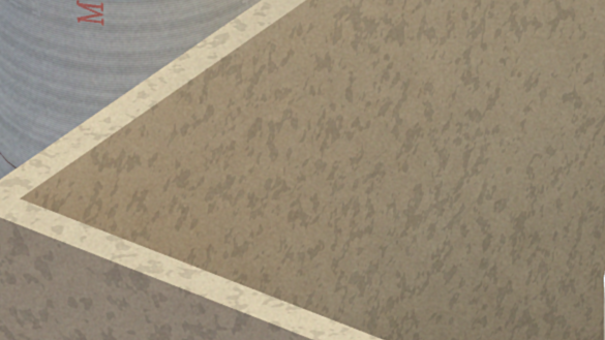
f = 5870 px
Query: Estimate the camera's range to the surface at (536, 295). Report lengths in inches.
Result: 44.6 in
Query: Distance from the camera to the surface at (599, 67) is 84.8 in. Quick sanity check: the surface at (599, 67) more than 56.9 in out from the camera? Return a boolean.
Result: True
